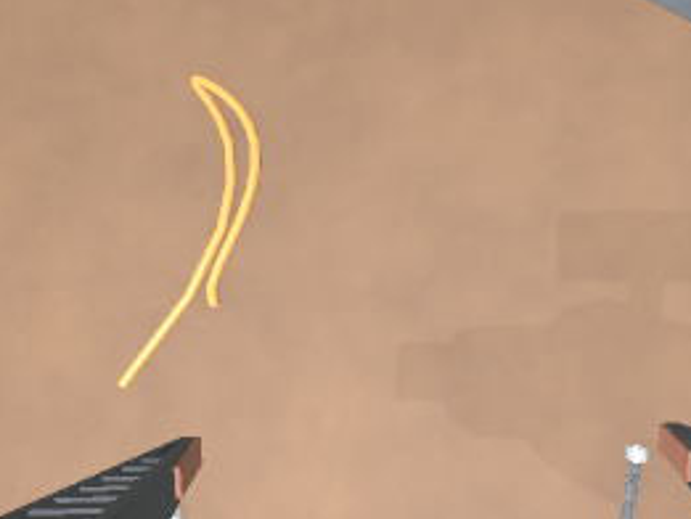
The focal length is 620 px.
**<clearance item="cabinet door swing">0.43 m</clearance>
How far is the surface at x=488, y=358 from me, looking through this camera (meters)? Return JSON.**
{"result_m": 0.295}

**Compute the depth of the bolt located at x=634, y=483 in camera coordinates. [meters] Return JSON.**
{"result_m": 0.263}

